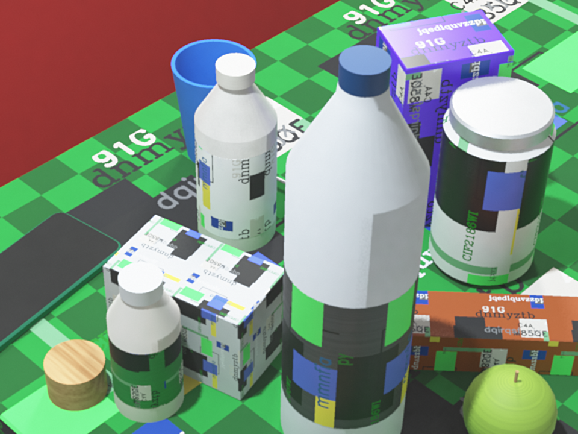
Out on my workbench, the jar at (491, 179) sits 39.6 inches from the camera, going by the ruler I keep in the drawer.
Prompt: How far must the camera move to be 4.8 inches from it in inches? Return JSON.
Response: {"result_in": 34.8}

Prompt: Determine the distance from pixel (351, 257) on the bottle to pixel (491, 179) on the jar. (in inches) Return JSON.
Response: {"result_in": 9}

